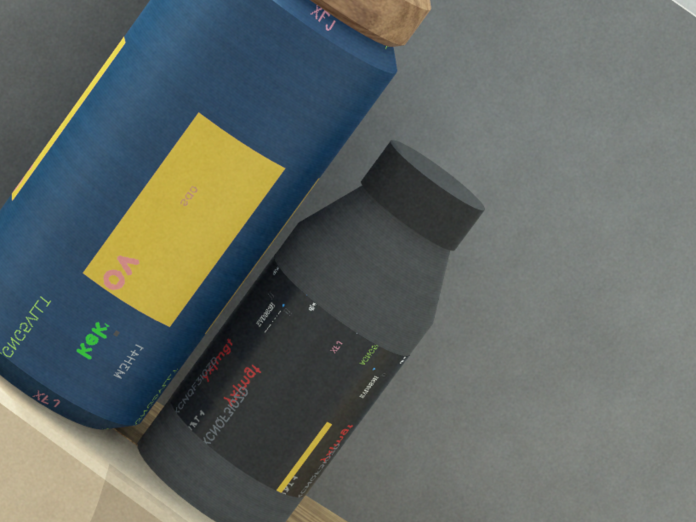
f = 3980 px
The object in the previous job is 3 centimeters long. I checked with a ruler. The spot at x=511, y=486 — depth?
Approximately 111.2 centimeters.
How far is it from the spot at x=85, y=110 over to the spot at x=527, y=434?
Approximately 17.7 centimeters.
